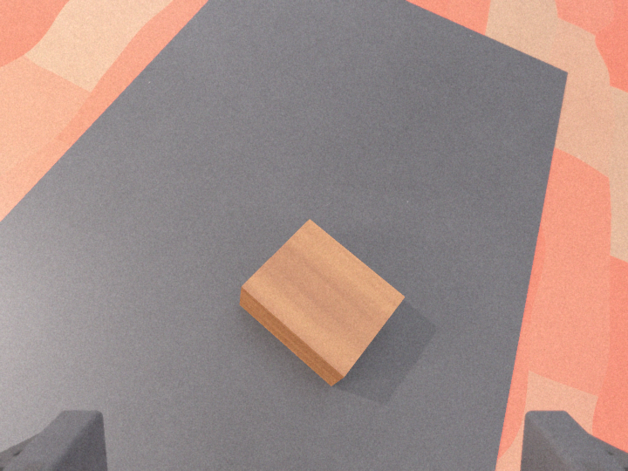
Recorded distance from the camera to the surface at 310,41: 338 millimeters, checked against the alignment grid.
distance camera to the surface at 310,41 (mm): 338
